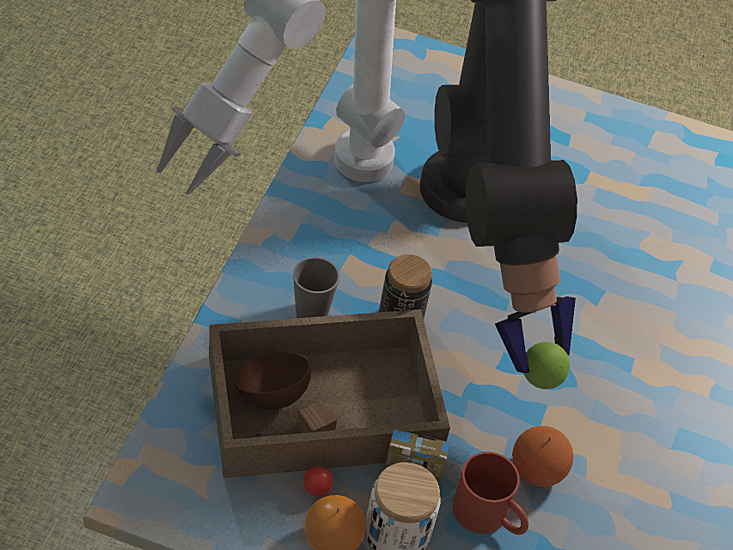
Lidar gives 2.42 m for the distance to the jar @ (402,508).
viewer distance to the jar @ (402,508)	2.42 m
